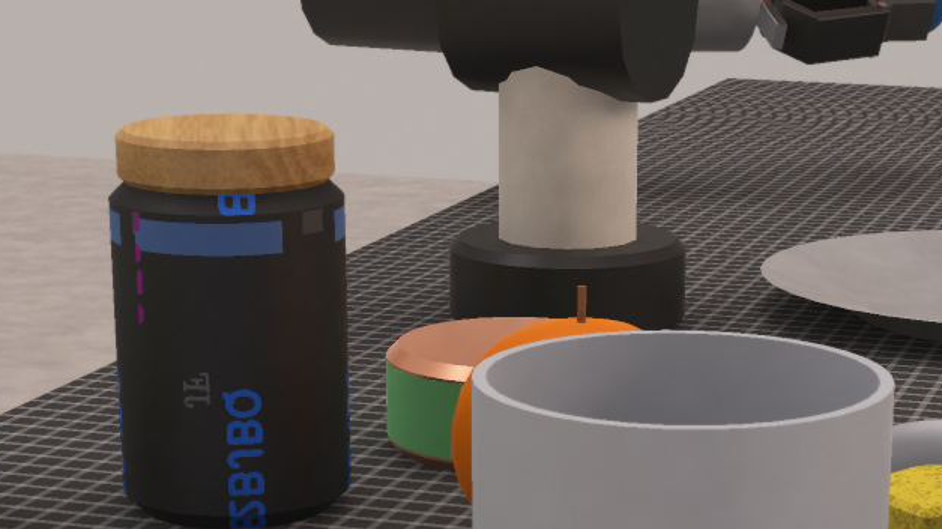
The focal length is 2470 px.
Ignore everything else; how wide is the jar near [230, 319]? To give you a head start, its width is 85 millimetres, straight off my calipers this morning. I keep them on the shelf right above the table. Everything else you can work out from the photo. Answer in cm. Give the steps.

True size ≈ 8.5 cm, as given
There's nothing to calculate: the width is 8.5 cm.
